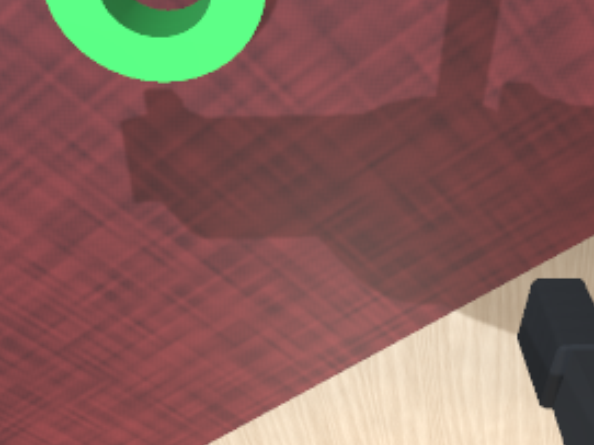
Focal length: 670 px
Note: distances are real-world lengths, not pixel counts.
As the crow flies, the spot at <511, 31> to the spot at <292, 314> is 15.3 cm.
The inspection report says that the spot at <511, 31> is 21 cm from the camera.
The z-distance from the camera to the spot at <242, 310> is 29.4 cm.
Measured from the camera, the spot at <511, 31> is 21 cm away.
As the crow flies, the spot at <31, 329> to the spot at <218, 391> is 8.9 cm.
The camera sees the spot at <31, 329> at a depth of 29.8 cm.
